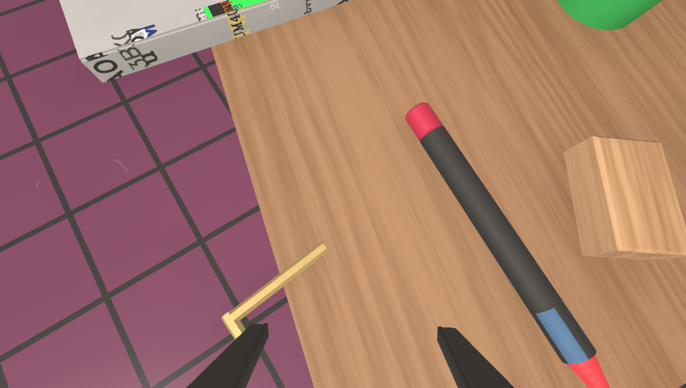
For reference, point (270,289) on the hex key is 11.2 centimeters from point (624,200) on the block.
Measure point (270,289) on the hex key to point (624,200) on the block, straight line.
11.2 centimeters

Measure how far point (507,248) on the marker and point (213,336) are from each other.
approx. 9.1 centimeters

